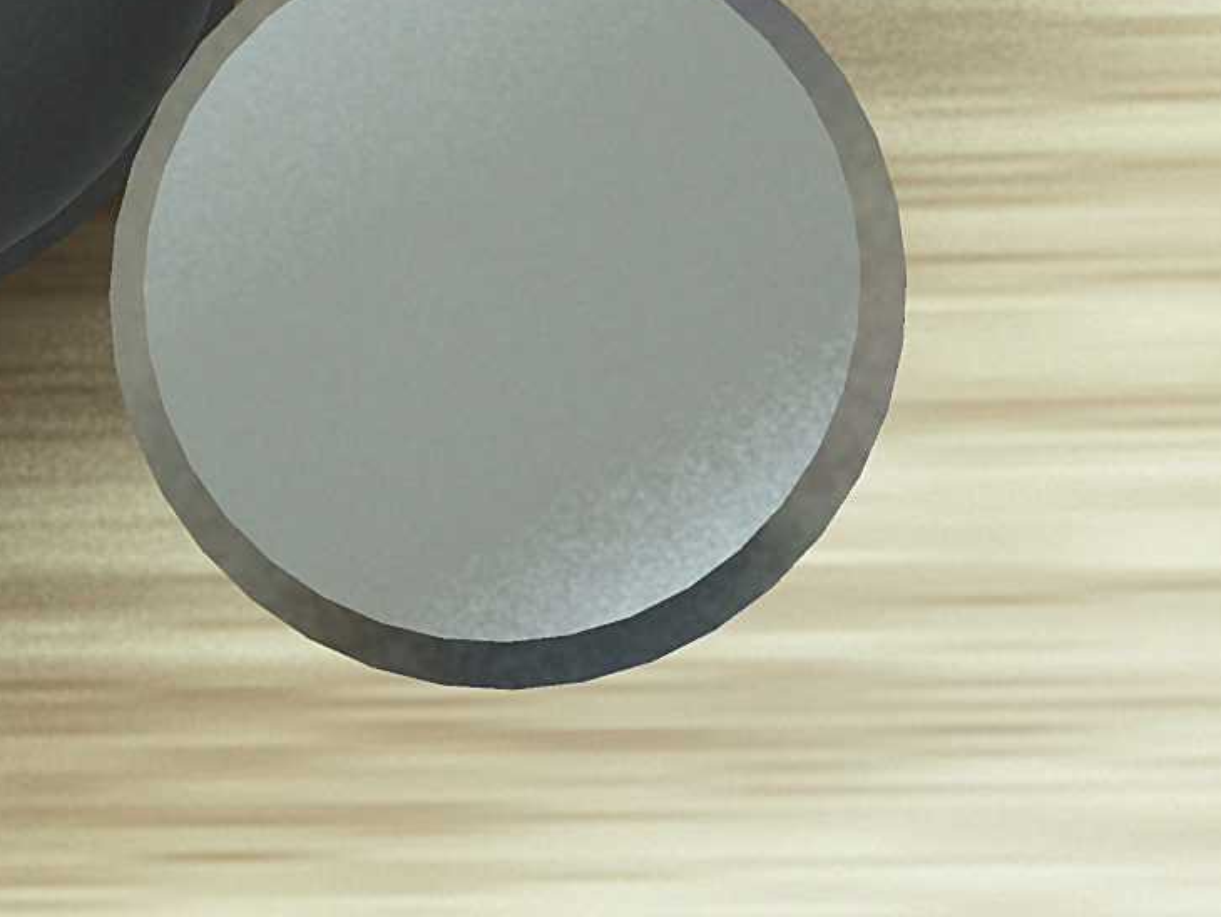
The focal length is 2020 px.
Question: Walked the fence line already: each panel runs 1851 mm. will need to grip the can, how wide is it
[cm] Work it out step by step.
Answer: Depth ≈ 16.5 cm
Opposite edges: (227, 575), (790, 11)
Size in the image = sqrt((790 - 227)^2 + (575 - 11)^2) = 797 px
Actual size = depth * size in the image / focal length = 16.5 * 797 / 2020 = 6.5 cm
